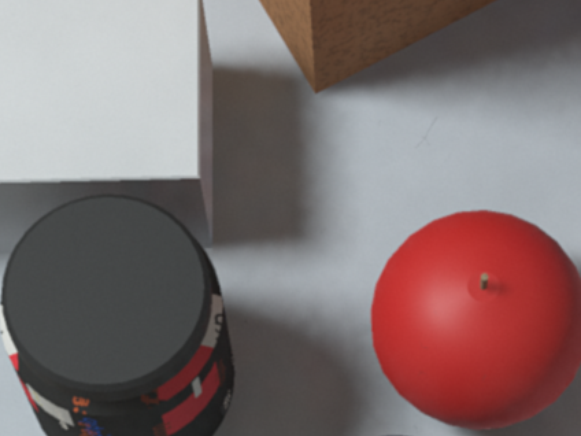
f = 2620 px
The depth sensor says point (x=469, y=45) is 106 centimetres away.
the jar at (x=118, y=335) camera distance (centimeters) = 91
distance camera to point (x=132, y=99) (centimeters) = 97
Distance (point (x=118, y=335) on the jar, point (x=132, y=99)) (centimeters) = 11
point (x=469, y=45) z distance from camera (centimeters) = 106
